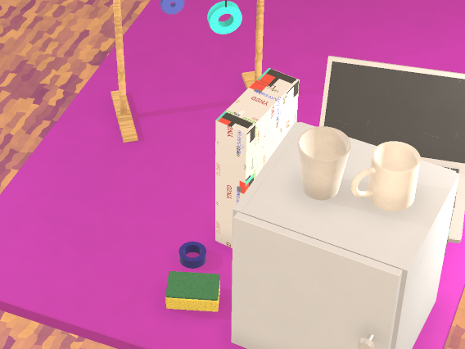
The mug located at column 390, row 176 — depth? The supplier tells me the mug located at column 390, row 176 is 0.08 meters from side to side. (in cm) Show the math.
Actual span = 8.0 cm (as stated)
Edges: (371, 164), (415, 187)
Apparent span = sqrt((415 - 371)^2 + (187 - 164)^2) = 50 px
Focal length: about 1210 px
Depth = focal length * actual span / apparent span = 1210 * 8.0 / 50 = 193.6 cm
